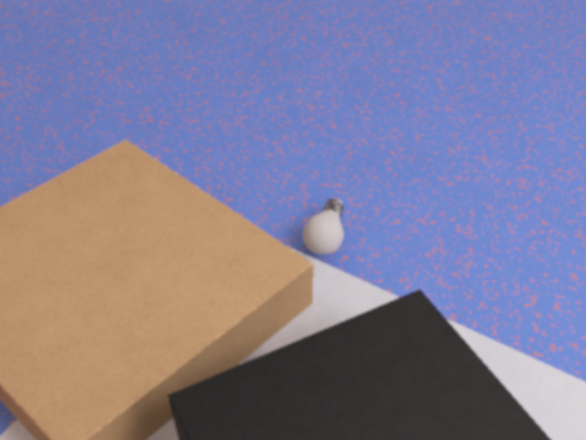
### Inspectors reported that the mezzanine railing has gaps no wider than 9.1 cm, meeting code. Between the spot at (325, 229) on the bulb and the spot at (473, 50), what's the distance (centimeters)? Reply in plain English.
The distance is about 30.9 centimeters.

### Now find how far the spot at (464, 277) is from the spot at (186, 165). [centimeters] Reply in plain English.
It comes to 22.7 centimeters.

